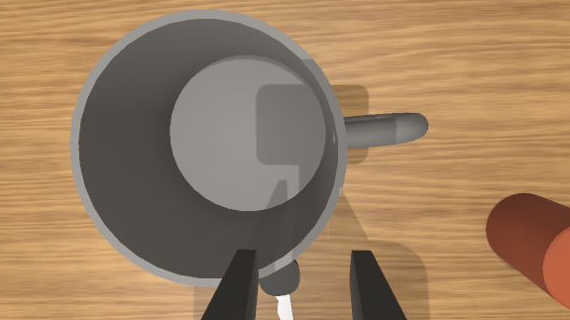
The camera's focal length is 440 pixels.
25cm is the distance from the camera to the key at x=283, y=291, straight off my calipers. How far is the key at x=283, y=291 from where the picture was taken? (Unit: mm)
250 millimeters
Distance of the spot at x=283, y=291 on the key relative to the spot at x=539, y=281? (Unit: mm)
129 millimeters
